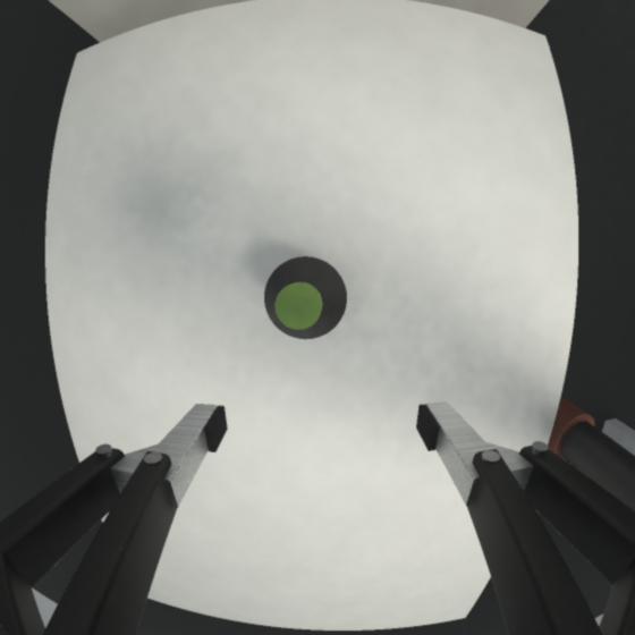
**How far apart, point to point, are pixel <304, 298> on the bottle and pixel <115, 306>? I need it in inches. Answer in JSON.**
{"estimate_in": 13}

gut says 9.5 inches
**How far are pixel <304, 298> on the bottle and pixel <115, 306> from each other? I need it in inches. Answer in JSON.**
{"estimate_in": 13}

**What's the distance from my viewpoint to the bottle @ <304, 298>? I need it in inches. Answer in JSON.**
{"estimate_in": 8}

